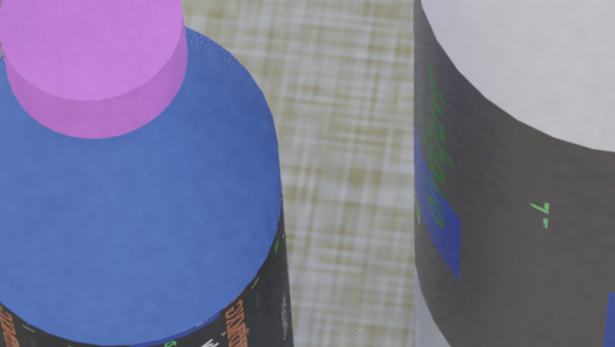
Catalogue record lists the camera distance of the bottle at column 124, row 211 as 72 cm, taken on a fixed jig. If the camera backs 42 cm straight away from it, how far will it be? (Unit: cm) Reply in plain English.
That would be 114 cm.

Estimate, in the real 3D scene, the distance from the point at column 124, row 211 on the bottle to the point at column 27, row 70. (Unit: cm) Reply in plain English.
Measured point to point, the point at column 124, row 211 on the bottle and the point at column 27, row 70 are 4 cm apart.

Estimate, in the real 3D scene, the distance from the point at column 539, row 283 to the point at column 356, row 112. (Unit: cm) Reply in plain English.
The straight-line distance between the point at column 539, row 283 and the point at column 356, row 112 is 16 cm.

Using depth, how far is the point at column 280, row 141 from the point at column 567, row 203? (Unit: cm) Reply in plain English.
The straight-line distance between the point at column 280, row 141 and the point at column 567, row 203 is 20 cm.

